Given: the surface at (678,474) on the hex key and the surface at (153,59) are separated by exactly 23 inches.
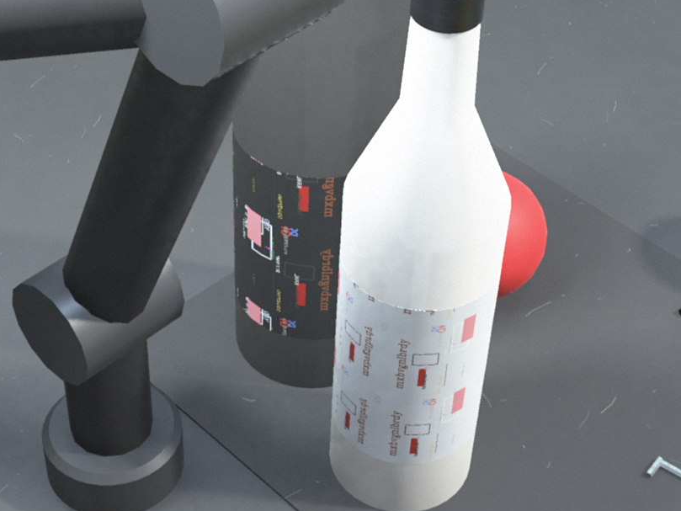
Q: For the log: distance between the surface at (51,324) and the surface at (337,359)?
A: 8 inches
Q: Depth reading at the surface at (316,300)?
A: 42 inches
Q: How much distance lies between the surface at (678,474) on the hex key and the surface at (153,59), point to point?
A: 23 inches
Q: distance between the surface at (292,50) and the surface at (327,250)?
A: 7 inches
